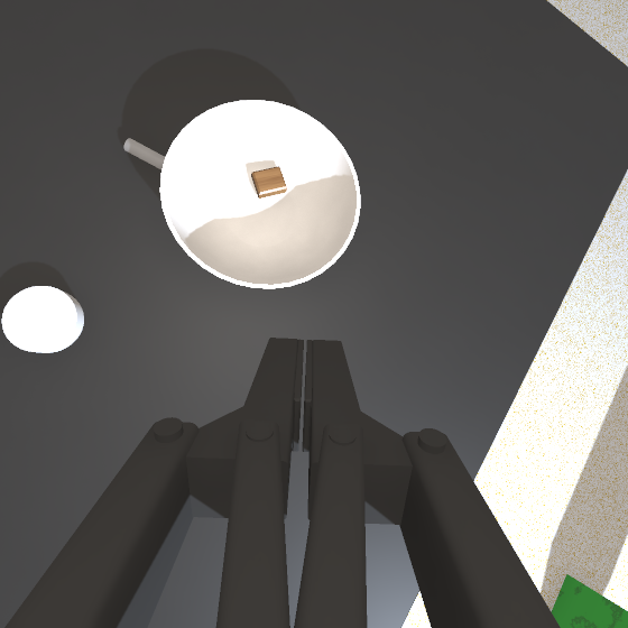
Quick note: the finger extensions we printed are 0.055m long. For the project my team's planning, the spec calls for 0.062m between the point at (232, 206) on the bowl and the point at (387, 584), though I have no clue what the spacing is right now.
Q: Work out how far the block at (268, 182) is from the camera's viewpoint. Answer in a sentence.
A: The camera sees the block at (268, 182) at a depth of 0.32m.
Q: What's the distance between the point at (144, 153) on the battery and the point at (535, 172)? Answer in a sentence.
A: Between the point at (144, 153) on the battery and the point at (535, 172), the distance is 0.367m.
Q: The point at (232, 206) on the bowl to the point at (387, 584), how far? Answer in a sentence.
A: The Euclidean distance from the point at (232, 206) on the bowl to the point at (387, 584) measures 0.328m.
